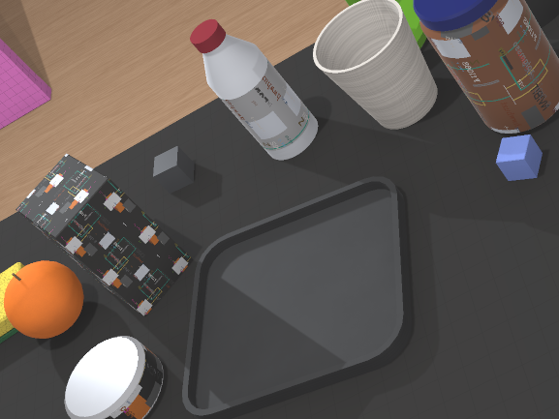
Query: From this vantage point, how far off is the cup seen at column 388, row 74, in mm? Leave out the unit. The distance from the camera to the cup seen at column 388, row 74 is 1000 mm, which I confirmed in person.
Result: 1000
